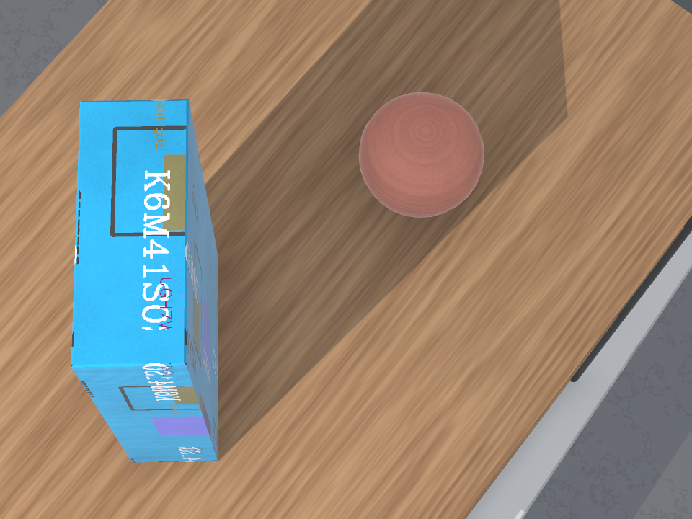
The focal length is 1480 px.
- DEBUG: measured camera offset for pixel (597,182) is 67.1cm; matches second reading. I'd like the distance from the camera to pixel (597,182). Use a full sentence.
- Pixel (597,182) sits 67.1cm from the camera.
